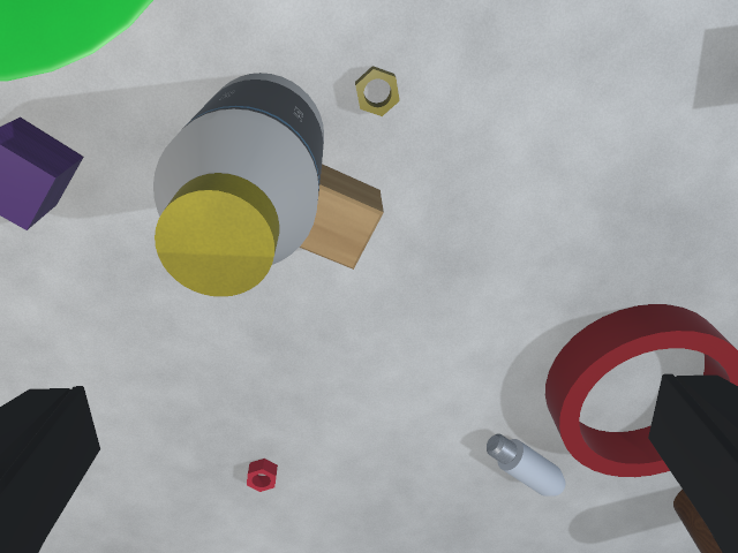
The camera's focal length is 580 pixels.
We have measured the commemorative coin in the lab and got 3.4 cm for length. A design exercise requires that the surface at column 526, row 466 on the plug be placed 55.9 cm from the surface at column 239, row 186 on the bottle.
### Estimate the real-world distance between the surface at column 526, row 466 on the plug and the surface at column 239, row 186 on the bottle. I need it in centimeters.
The Euclidean distance from the surface at column 526, row 466 on the plug to the surface at column 239, row 186 on the bottle measures 24.3 cm.

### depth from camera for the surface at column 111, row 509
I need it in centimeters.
Measured from the camera, the surface at column 111, row 509 is 34.5 cm away.

